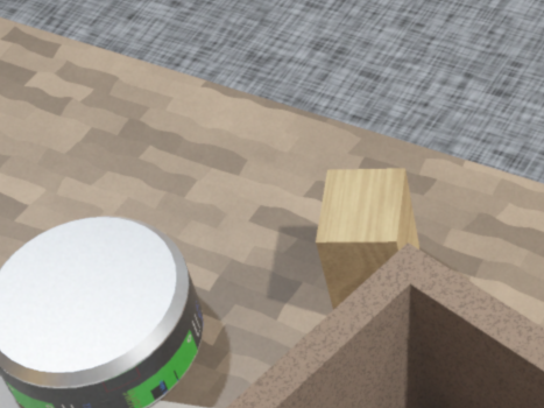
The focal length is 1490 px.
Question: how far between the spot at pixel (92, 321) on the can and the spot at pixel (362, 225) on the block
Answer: It's about 11.1 cm.

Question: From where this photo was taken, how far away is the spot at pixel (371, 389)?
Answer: That's 52.2 cm.

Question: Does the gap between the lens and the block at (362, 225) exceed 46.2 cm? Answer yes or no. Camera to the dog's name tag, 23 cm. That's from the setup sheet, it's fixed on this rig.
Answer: Yes.

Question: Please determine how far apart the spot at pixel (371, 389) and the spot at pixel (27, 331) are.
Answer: Around 14.2 cm, point to point.

